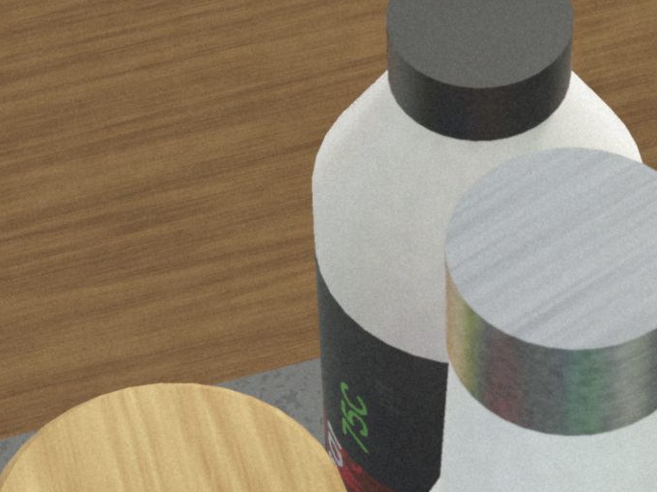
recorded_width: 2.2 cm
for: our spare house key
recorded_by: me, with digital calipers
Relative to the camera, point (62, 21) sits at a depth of 105.4 cm.
